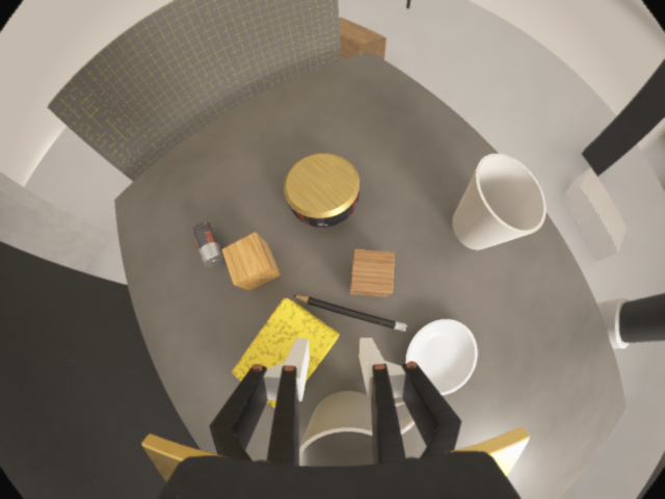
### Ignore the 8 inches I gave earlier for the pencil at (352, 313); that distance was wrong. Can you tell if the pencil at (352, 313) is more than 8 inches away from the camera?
Yes

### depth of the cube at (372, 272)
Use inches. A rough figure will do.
9 inches

